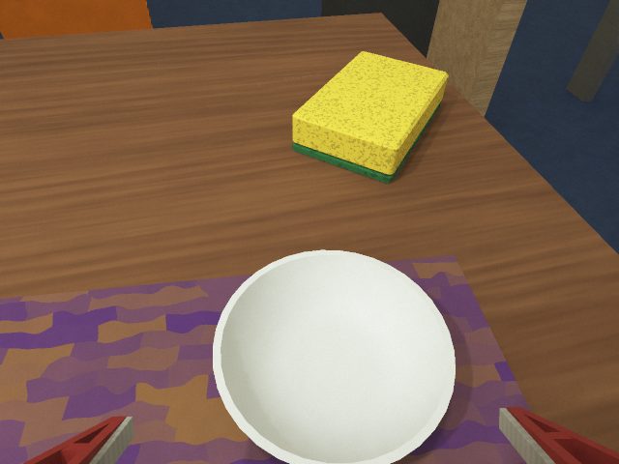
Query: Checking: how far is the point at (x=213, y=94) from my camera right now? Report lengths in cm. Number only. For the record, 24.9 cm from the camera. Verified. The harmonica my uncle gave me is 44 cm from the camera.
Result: 24.9
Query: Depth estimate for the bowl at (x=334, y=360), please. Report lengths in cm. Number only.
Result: 13.2
